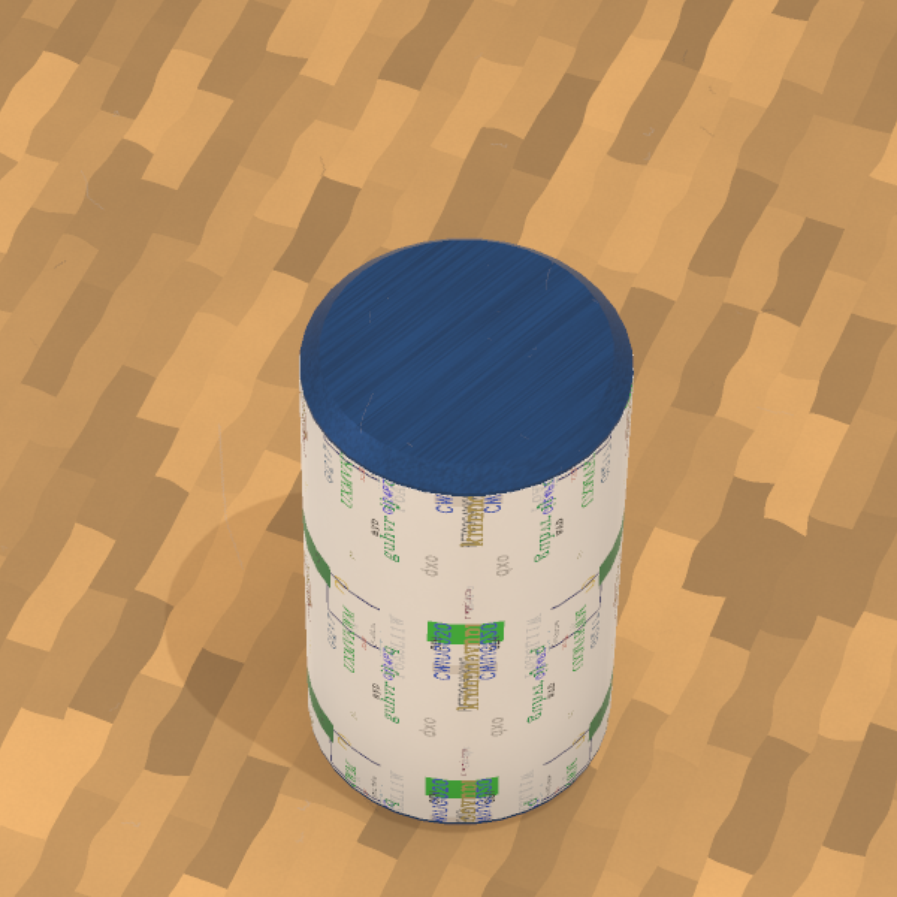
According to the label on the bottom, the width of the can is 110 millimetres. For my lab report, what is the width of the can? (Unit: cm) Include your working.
Physical size = 11.0 cm (your figure)
No estimate is needed, so the answer is 11.0 cm.
